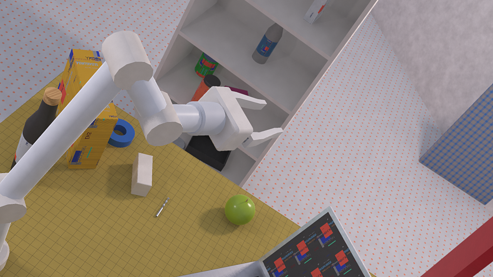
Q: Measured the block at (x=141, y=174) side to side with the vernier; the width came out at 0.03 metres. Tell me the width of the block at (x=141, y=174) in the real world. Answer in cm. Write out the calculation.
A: True size = 3.0 cm (your figure)
There's nothing to calculate: the width is 3.0 cm.
